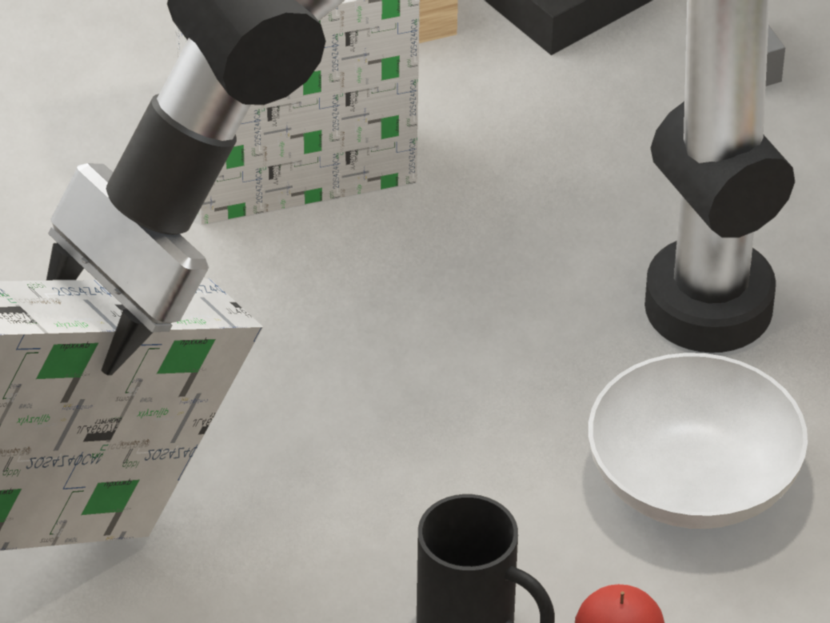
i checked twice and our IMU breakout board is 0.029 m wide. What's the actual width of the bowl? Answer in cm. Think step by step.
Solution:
Distance from the camera ≈ 263.6 cm
Edges: (589, 440), (807, 440)
Size in pixels = 807 - 589 = 218 px
Focal length ≈ 3800 px
Real size = distance from the camera × size in pixels / focal length = 263.6 × 218 / 3800 = 15.1 cm
